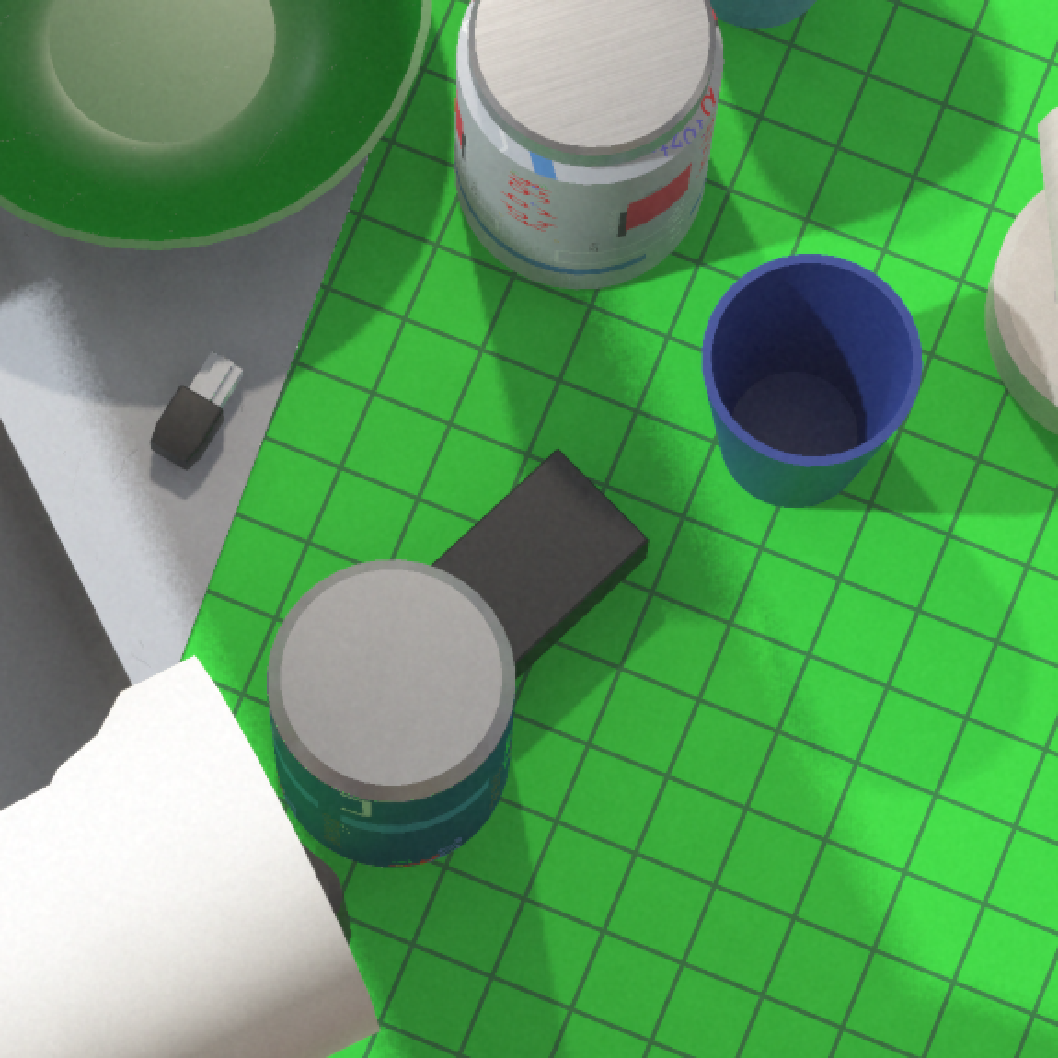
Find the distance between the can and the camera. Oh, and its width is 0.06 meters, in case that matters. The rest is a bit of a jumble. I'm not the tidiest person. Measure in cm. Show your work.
Physical size = 6.0 cm (given)
Endpoints: (271, 713), (512, 713)
Size in the image = 512 − 271 = 241 px
Focal length ≈ 5500 px
Distance = focal length × physical size ÷ size in the image = 5500 × 6.0 ÷ 241 = 136.9 cm
